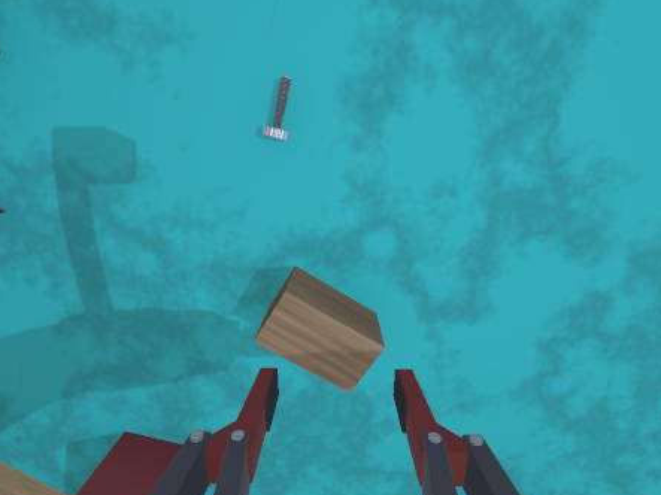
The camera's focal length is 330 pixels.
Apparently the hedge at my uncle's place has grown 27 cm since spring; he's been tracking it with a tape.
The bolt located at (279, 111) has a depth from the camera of 18 cm.
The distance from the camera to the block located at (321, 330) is 18 cm.
